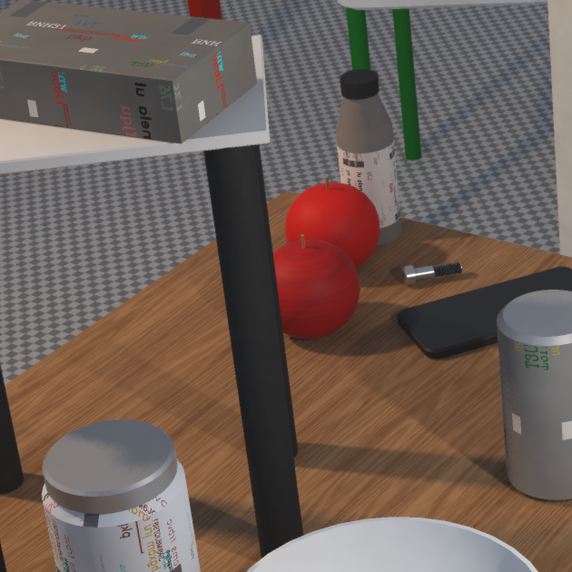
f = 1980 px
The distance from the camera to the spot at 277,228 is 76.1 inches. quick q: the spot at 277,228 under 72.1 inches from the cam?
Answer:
No.
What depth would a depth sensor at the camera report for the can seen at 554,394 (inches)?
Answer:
56.7 inches.
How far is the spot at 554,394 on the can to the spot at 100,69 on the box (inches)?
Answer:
16.3 inches.
